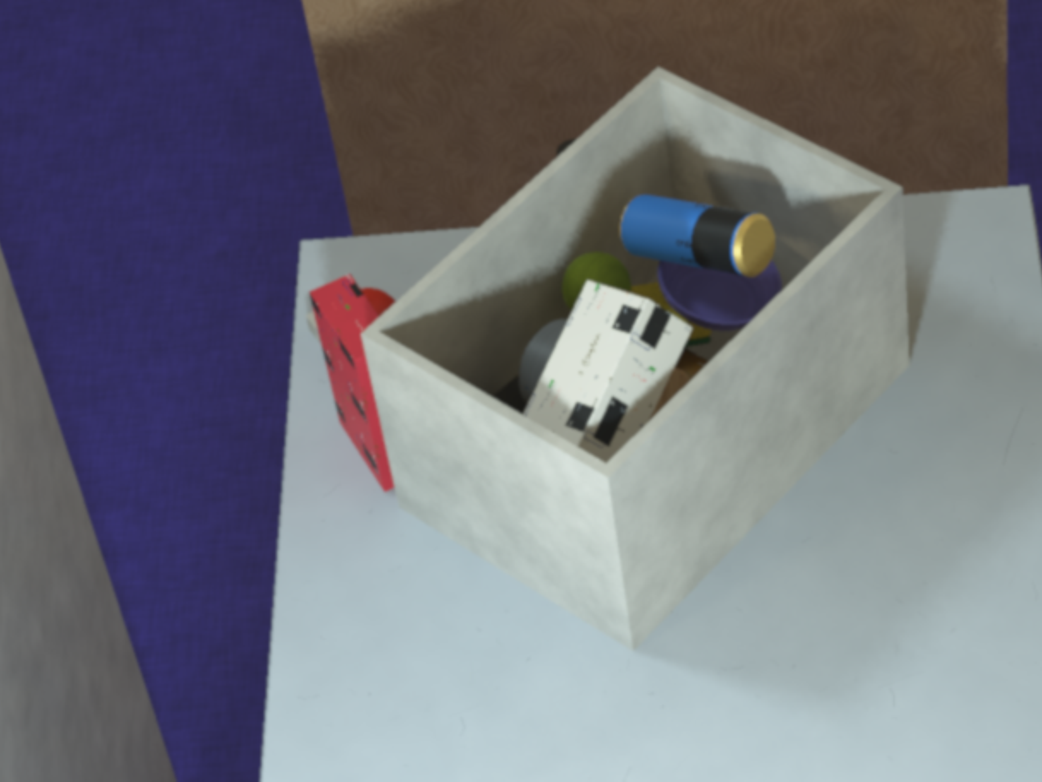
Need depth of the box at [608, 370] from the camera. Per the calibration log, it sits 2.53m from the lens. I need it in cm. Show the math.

Depth = 253.0 cm (from the question)
So the depth is 253.0 cm.
